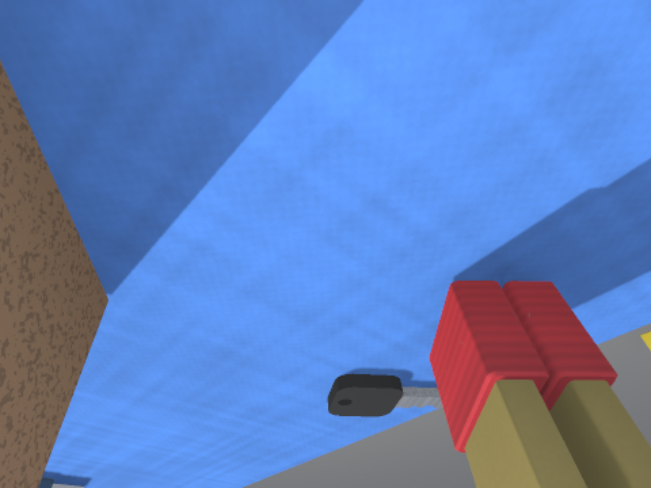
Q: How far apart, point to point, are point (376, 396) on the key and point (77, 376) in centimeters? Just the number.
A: 7.4
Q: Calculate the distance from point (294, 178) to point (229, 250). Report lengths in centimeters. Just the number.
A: 2
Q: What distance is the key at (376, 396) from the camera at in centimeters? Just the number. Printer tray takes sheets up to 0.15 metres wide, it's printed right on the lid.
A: 11.2
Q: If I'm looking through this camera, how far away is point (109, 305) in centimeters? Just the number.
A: 8.2
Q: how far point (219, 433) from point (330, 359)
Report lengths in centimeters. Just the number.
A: 5.9
